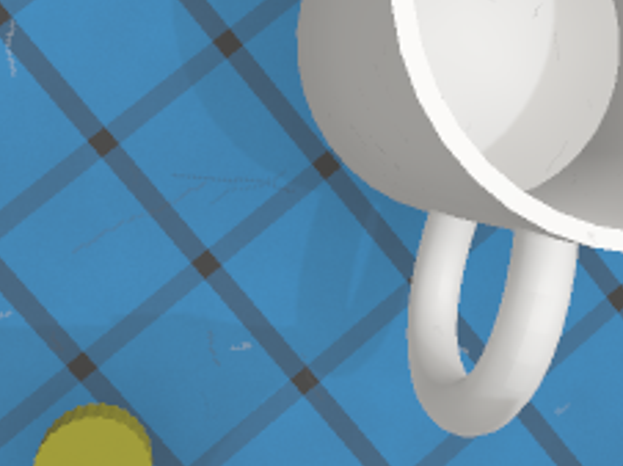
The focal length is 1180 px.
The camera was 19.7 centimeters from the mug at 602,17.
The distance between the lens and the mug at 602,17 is 19.7 centimeters.
